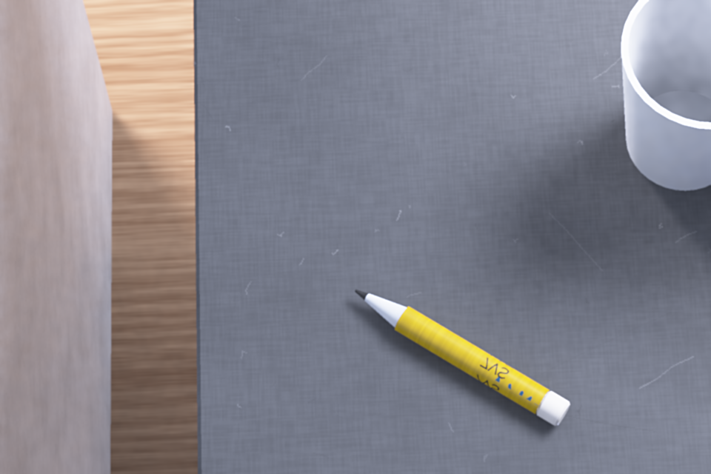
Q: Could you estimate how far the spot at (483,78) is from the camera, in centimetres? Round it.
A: 116 centimeters
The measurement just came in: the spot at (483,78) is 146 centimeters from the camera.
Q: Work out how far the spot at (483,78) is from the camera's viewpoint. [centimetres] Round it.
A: 146 centimeters
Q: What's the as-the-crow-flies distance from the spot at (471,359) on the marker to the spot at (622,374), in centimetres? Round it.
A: 10 centimeters
